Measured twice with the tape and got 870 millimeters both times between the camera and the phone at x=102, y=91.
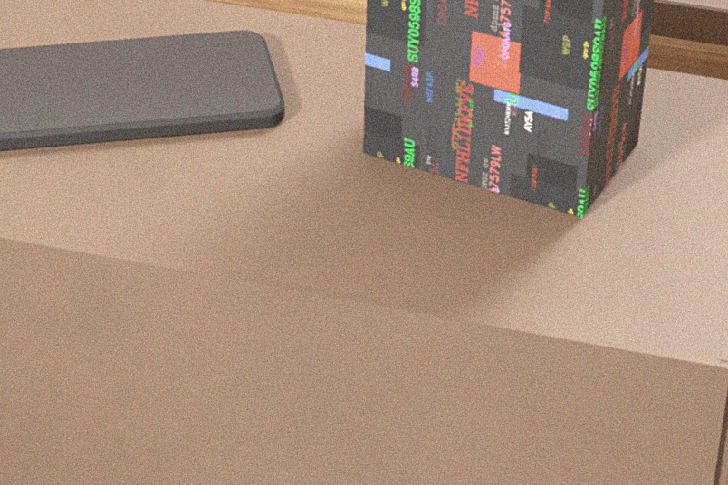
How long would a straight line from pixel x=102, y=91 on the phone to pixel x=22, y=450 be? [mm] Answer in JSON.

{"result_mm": 149}

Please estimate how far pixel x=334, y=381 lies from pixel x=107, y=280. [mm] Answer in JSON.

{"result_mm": 93}

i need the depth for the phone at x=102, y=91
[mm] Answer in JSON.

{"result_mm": 870}

